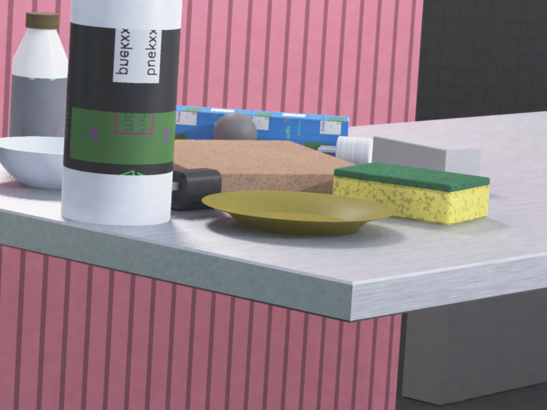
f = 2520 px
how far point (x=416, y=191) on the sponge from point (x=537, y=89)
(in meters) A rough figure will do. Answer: The straight-line distance between point (x=416, y=191) on the sponge and point (x=537, y=89) is 3.6 m.
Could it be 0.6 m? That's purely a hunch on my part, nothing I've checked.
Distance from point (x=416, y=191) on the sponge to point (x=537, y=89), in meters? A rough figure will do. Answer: In the real scene, point (x=416, y=191) on the sponge and point (x=537, y=89) are separated by 3.6 m, point to point.
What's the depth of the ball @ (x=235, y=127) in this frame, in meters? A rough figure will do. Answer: The camera depth at the ball @ (x=235, y=127) is 2.4 m.
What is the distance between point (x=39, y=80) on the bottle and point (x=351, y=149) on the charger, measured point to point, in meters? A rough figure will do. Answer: The vector from point (x=39, y=80) on the bottle to point (x=351, y=149) on the charger has a length of 0.3 m.
